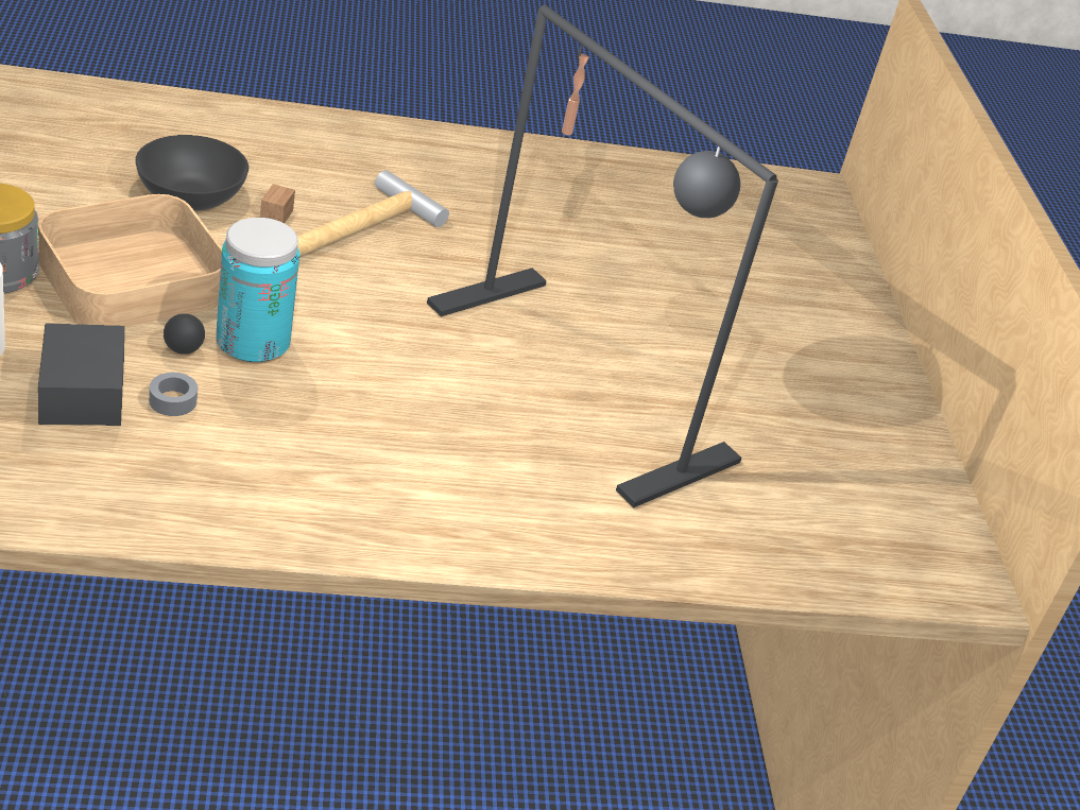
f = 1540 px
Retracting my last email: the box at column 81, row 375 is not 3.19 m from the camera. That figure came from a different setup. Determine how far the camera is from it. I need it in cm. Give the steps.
True size ≈ 8.0 cm
Edges: (39, 373), (122, 376)
Apparent size = sqrt((122 - 39)^2 + (376 - 373)^2) = 83 px
Depth = focal length * true size / apparent size = 1540 * 8.0 / 83 = 148.4 cm
